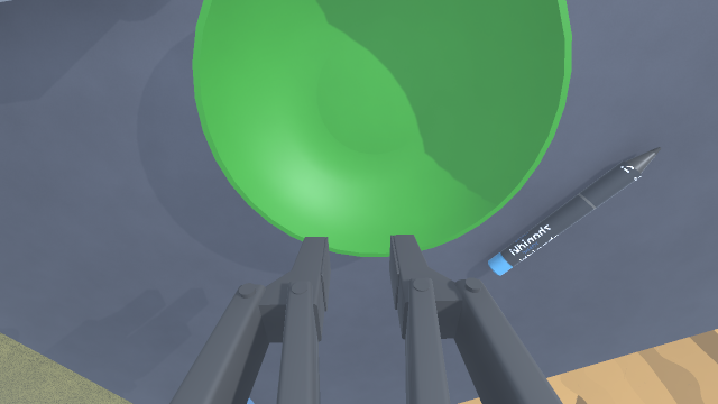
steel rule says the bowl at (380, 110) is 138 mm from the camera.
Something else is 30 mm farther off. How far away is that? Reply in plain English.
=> It works out to 168 mm.
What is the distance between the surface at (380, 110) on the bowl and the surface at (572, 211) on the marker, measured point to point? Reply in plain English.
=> I get 113 mm.
